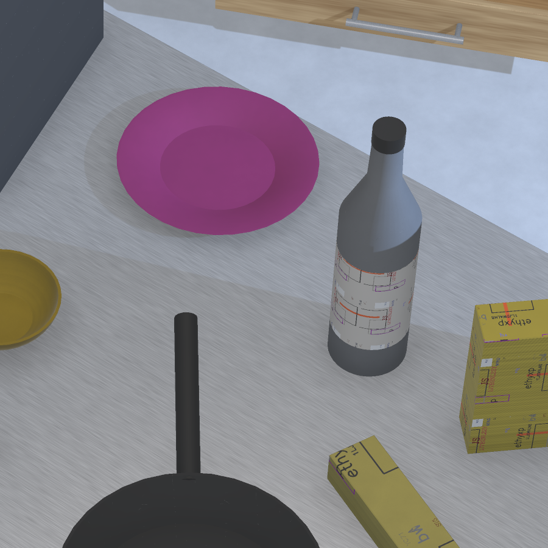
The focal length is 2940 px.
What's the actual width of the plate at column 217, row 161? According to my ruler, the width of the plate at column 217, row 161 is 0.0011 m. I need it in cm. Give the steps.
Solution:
0.0011 m can't be right, so I'll go by the picture.
Distance ≈ 294.5 cm
Edge pixels: (117, 160), (318, 160)
Size in the image = 318 - 117 = 201 px
Real size = distance · size in the image / focal length = 294.5 · 201 / 2940 = 20.1 cm
